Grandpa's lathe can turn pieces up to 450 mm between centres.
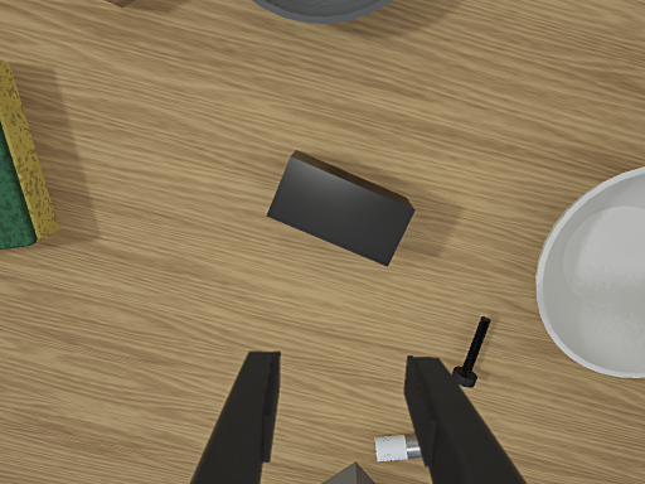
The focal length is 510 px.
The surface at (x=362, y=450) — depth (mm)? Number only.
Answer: 328
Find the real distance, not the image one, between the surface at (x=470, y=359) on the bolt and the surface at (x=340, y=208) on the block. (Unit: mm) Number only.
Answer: 125
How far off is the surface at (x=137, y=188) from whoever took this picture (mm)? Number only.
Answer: 286
